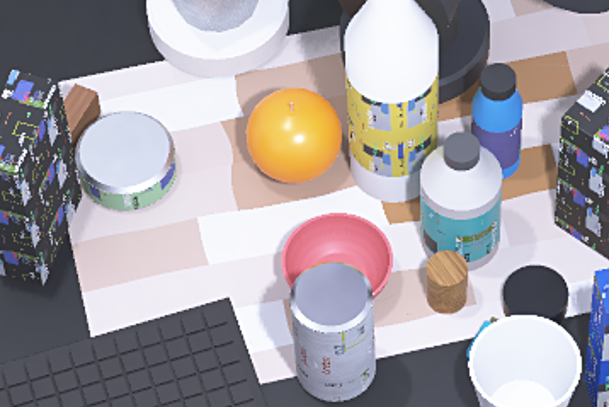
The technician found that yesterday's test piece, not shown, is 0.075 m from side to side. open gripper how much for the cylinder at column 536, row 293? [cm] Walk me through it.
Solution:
Distance from the camera ≈ 228.5 cm
Edges: (503, 287), (567, 297)
Size in the image = √((567 - 503)² + (297 - 287)²) = 65 px
Focal length ≈ 2740 px
Real size = distance from the camera · size in the image / focal length = 228.5 · 65 / 2740 = 5.4 cm
